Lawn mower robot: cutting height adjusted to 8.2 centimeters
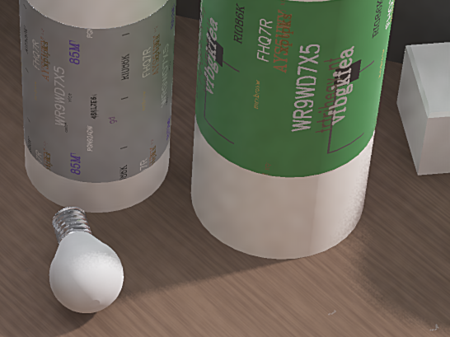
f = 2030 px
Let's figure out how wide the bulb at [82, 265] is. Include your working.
Depth ≈ 66.1 cm
Edge pixels: (53, 259), (119, 259)
Size in pixels = 119 - 53 = 66 px
Real size = depth * size in pixels / focal length = 66.1 * 66 / 2030 = 2.1 cm
